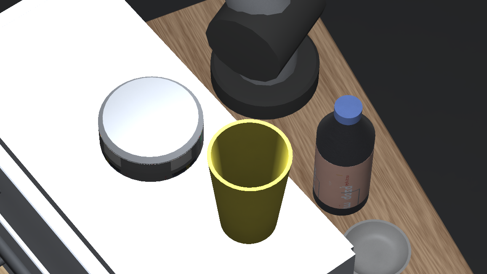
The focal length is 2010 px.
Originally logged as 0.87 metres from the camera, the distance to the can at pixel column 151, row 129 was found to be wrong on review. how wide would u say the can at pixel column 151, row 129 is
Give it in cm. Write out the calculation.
Distance ≈ 160.8 cm
Opposite edges: (99, 132), (203, 125)
Apparent size = √((203 − 99)² + (132 − 125)²) = 104 px
Actual size = distance × apparent size ÷ focal length = 160.8 × 104 ÷ 2010 = 8.3 cm
